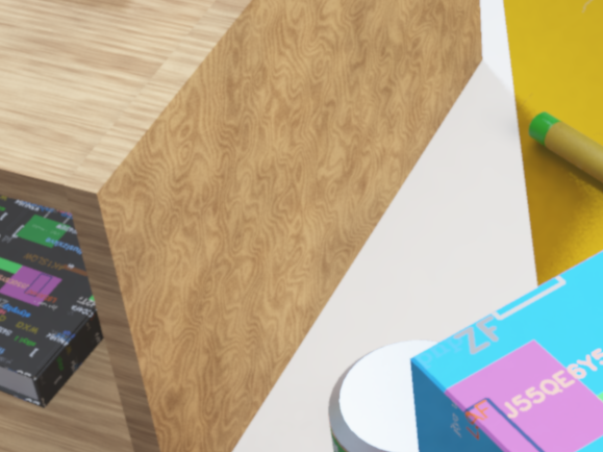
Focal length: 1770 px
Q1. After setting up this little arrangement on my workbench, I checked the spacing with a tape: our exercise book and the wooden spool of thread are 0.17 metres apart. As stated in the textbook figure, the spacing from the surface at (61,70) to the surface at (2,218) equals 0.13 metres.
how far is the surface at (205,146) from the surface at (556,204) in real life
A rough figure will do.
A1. It comes to 0.16 metres.

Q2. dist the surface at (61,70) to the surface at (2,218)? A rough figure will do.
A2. Straight line: 0.13 metres.

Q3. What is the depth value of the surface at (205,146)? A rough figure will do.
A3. That's 0.45 metres.

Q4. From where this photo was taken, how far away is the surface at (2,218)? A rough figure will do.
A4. It's 0.56 metres away.

